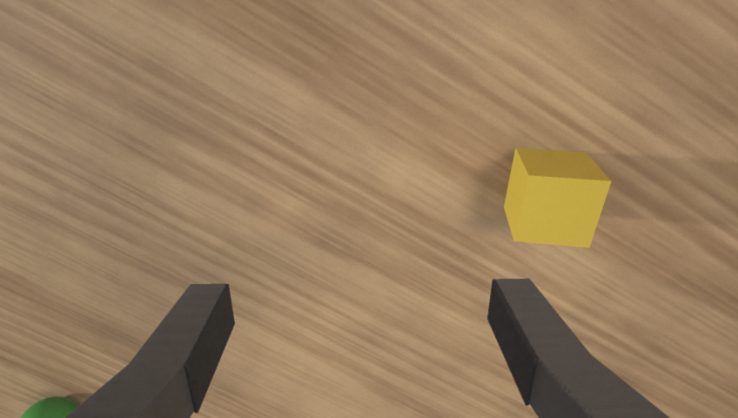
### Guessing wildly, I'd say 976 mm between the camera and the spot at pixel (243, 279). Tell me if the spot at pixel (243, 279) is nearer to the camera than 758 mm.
Yes

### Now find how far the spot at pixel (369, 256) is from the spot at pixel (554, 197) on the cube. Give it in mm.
108 mm

